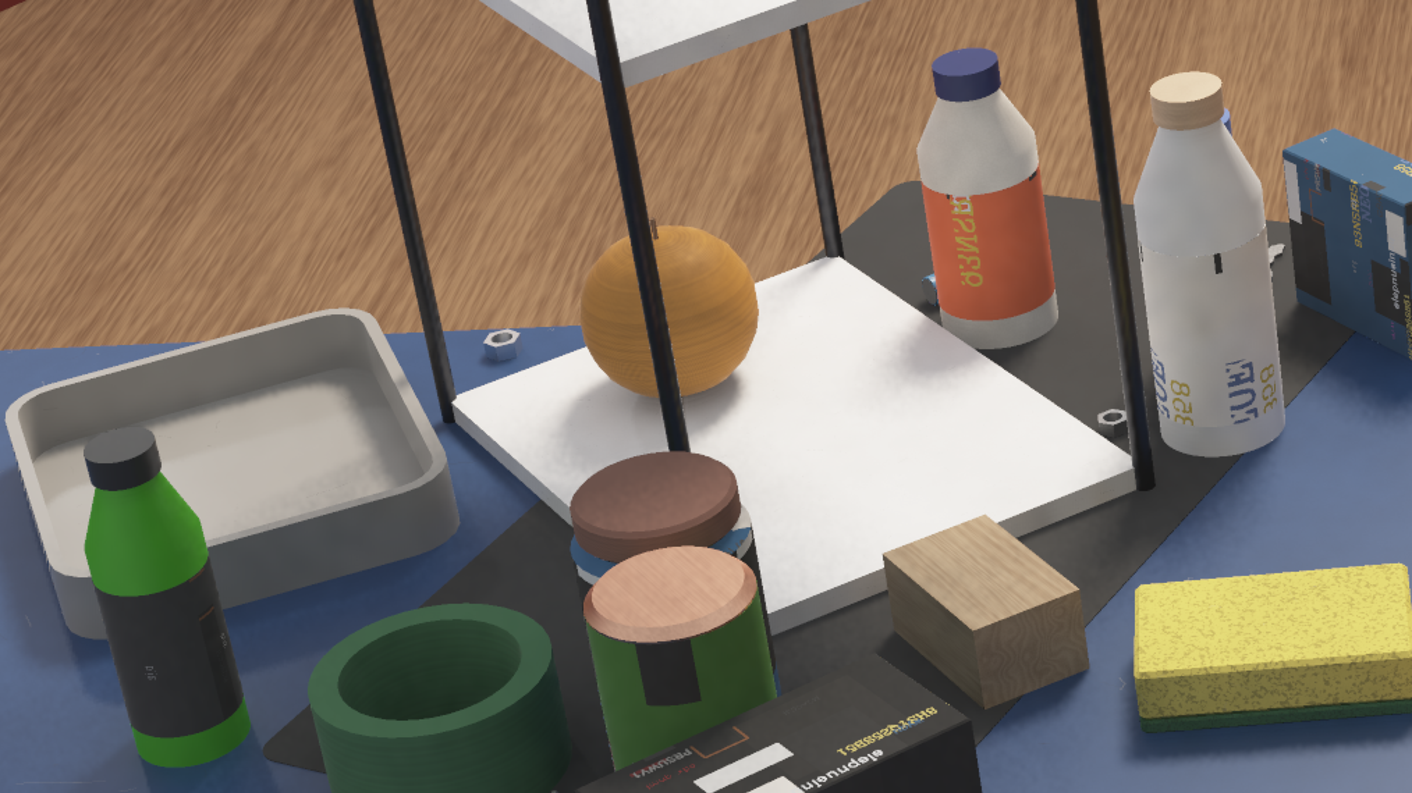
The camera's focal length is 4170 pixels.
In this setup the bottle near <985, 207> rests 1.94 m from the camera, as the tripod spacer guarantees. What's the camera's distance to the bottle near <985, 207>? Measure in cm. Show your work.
Distance = 194.0 cm (from the question)
There's nothing to calculate: the depth is 194.0 cm.
